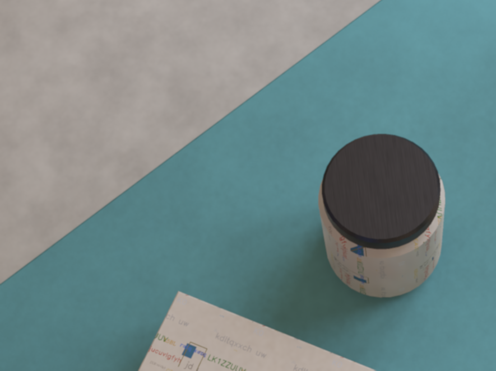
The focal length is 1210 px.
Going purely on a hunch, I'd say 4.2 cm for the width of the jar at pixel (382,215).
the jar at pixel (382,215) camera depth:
74.7 cm
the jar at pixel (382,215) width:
7.8 cm
